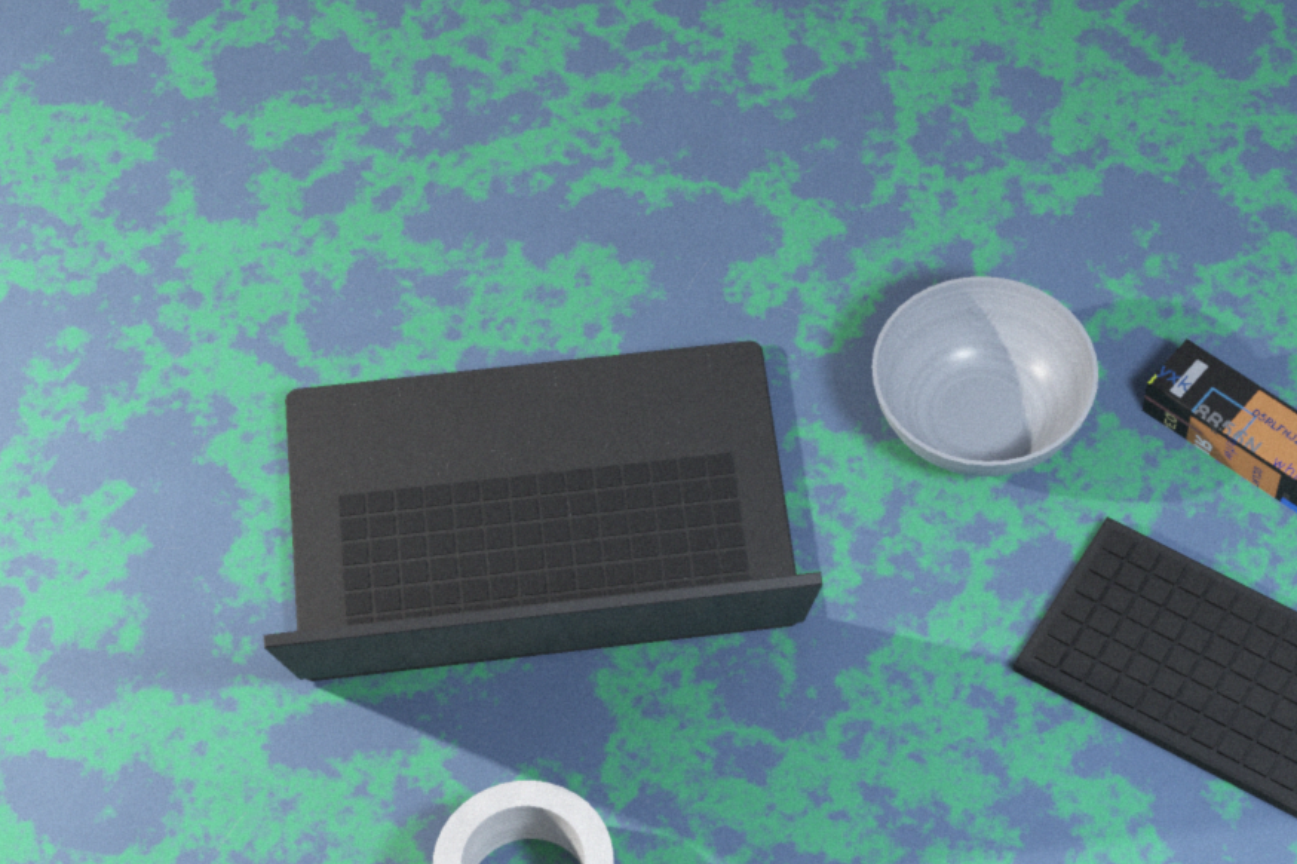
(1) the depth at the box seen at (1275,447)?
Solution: around 2.08 metres
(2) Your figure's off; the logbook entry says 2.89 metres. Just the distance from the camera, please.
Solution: 2.89 metres
